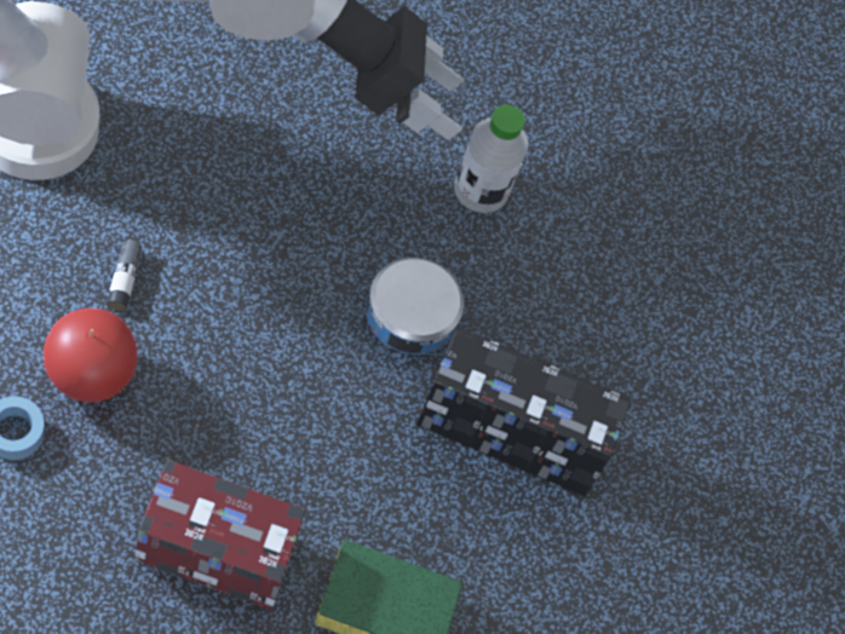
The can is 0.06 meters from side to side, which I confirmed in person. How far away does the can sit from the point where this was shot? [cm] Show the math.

Actual span: about 6.0 cm (as stated)
Opposite edges: (371, 291), (459, 321)
Span in pixels = sqrt((459 - 371)^2 + (321 - 291)^2) = 93 px
Focal length: about 1870 px
Depth = focal length * actual span / span in pixels = 1870 * 6.0 / 93 = 120.6 cm
